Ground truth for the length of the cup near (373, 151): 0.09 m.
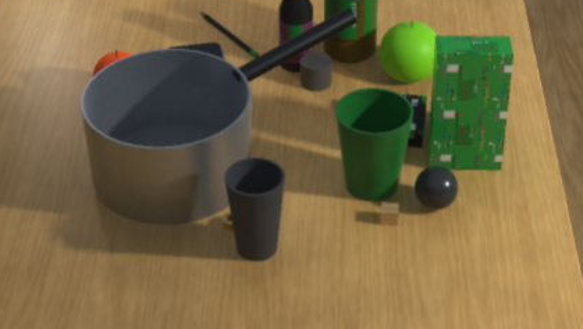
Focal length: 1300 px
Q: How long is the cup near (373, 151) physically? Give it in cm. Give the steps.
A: Physical size ≈ 9.0 cm (as stated)
Answer: 9.0 cm
